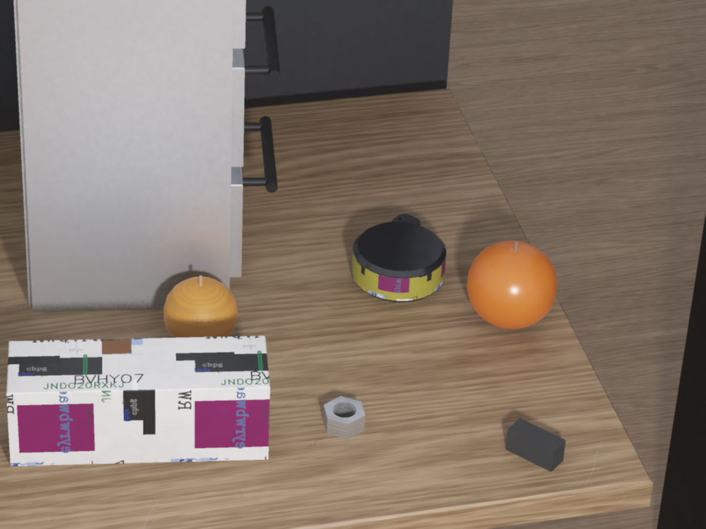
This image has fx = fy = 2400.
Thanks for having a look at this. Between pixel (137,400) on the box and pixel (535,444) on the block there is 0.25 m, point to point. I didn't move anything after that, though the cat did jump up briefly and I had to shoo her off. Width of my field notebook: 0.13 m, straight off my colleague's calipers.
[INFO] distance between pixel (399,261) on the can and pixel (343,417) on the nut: 0.14 m
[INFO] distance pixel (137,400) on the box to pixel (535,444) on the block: 0.25 m
